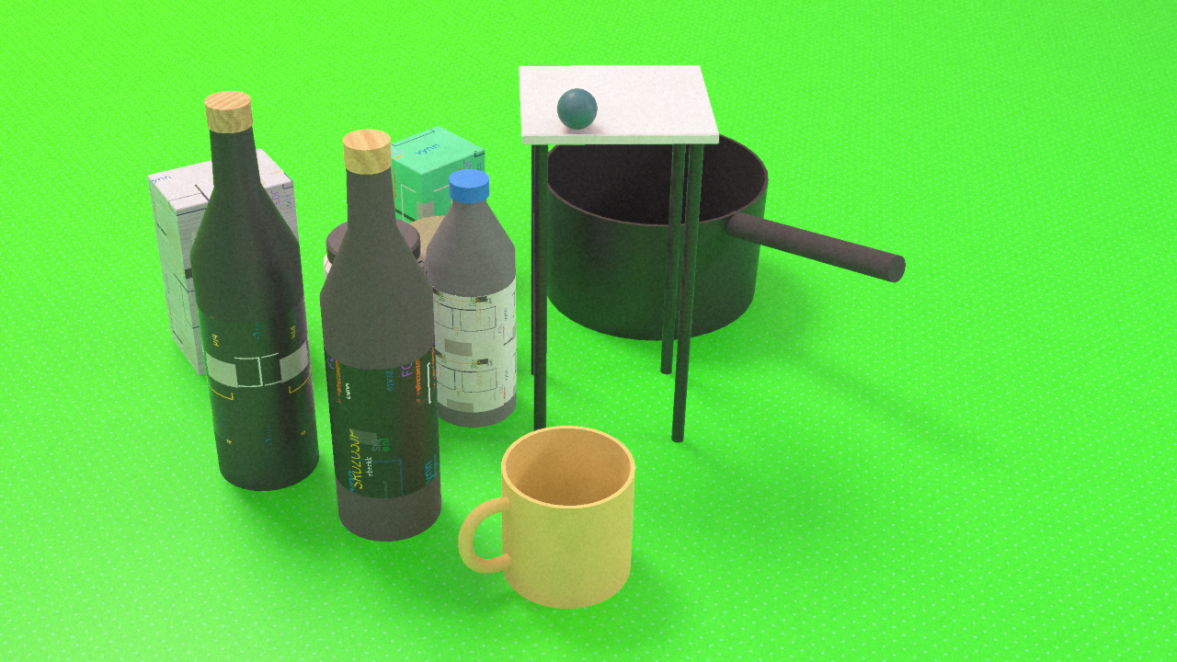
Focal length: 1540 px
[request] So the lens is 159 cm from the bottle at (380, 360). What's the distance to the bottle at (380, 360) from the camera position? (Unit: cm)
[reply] 159 cm, as you mentioned.
